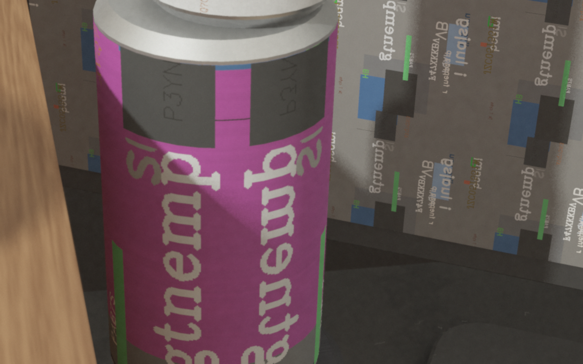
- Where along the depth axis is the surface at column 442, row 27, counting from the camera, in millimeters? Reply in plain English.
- The distance between the lens and the surface at column 442, row 27 is 479 mm.
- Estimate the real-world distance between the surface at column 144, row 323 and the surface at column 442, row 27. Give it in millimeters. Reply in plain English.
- Taking depth into account, the surface at column 144, row 323 and the surface at column 442, row 27 are 182 mm apart.
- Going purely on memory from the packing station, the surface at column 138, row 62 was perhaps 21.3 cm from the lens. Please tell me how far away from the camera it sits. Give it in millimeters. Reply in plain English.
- The surface at column 138, row 62 has a depth from the camera of 320 mm.
